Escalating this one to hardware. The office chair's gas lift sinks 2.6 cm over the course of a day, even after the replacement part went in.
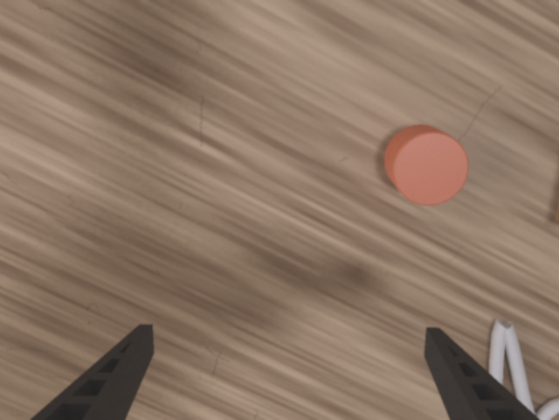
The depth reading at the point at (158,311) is 24 cm.
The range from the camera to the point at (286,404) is 25 cm.
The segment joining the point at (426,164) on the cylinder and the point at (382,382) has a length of 11 cm.
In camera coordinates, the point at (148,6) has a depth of 21 cm.
